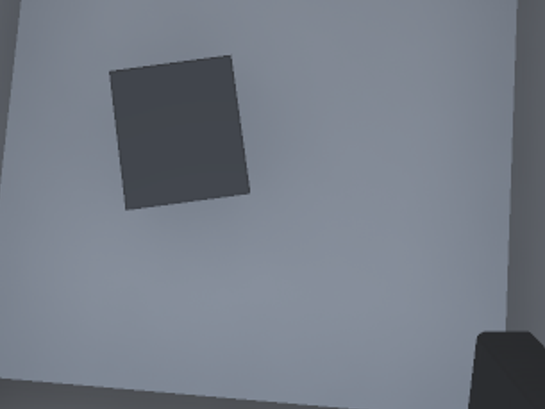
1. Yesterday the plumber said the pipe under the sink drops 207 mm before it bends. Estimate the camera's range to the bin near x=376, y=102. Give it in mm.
234
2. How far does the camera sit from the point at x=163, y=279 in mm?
229
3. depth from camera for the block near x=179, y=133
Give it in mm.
191
